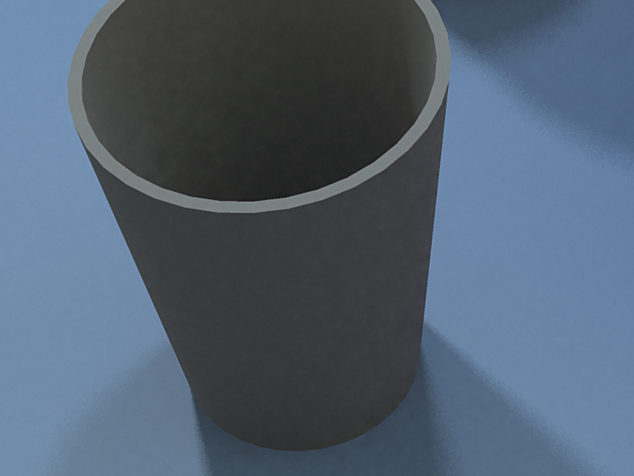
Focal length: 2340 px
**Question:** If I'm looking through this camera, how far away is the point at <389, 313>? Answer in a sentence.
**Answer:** The point at <389, 313> is at a depth of 52.1 centimeters.

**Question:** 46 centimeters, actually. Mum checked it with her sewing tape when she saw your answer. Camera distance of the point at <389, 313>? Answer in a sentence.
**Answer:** In camera coordinates, the point at <389, 313> has a depth of 46 centimeters.

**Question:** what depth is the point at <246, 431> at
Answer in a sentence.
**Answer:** The point at <246, 431> is at a depth of 48.7 centimeters.

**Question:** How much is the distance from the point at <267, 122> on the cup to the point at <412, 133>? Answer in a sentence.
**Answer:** A string stretched from the point at <267, 122> on the cup to the point at <412, 133> would measure 7.2 centimeters.

